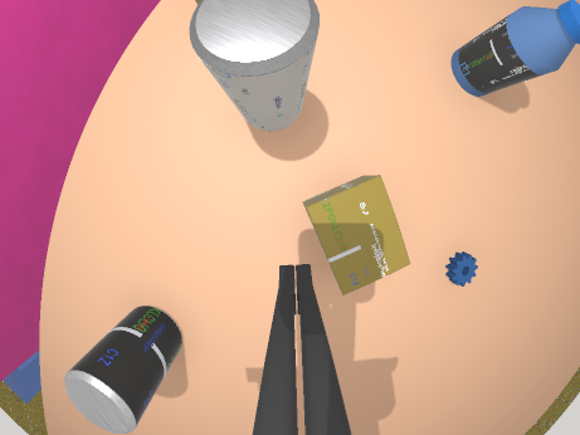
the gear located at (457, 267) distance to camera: 22.5 cm
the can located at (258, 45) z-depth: 8.6 cm
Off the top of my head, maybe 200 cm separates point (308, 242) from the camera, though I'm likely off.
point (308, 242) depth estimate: 23.4 cm
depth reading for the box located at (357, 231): 18.7 cm
